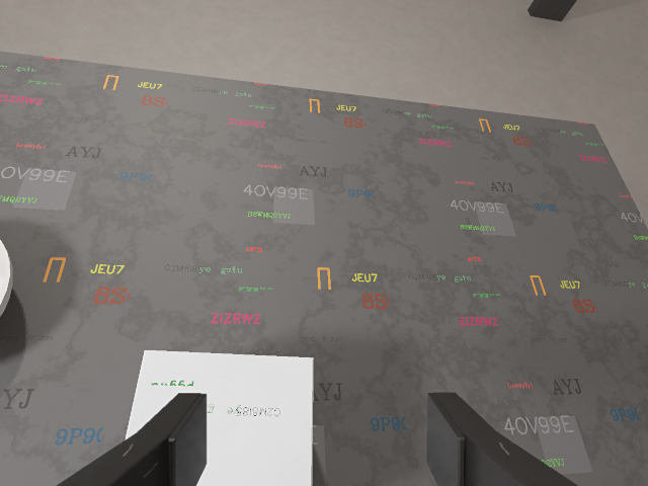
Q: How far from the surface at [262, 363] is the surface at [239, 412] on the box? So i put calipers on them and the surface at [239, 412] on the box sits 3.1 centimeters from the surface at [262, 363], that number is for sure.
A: 3.1 centimeters
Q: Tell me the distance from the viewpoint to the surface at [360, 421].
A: 34.6 centimeters
